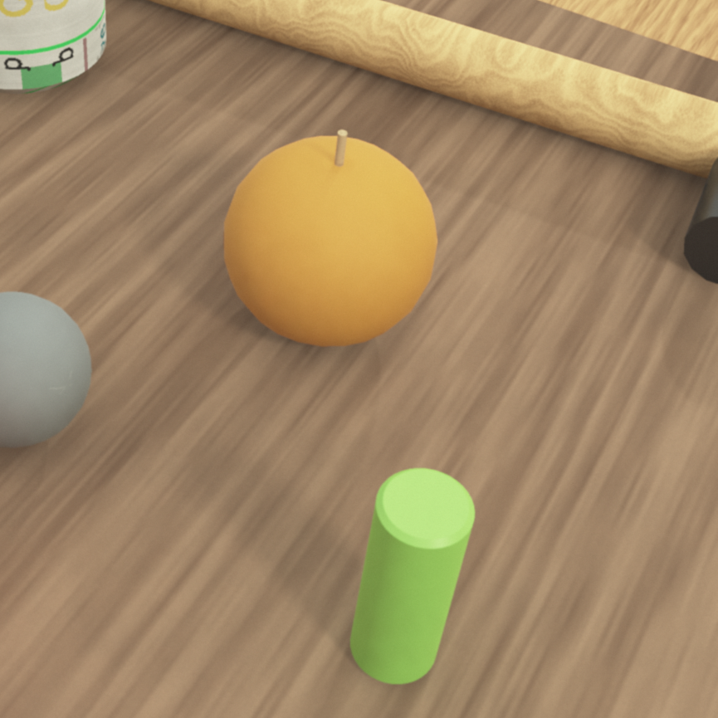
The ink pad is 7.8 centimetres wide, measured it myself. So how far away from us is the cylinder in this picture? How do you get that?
Actual size: about 2.0 cm
Endpoints: (364, 567), (455, 585)
Apparent size = sqrt((455 - 364)^2 + (585 - 567)^2) = 93 px
Focal length: about 1290 px
Distance = focal length * actual size / apparent size = 1290 * 2.0 / 93 = 27.7 cm
